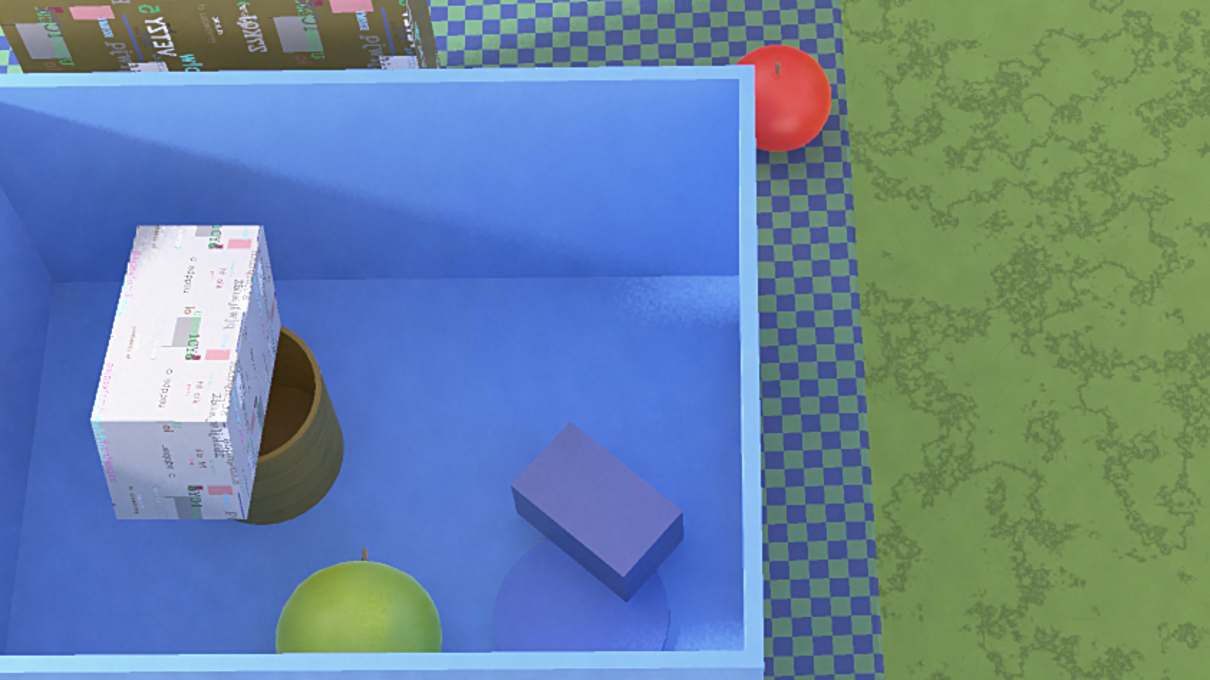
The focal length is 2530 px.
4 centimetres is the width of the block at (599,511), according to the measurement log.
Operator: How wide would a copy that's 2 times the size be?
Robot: 8 centimetres
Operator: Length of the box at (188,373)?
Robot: 10.6 centimetres
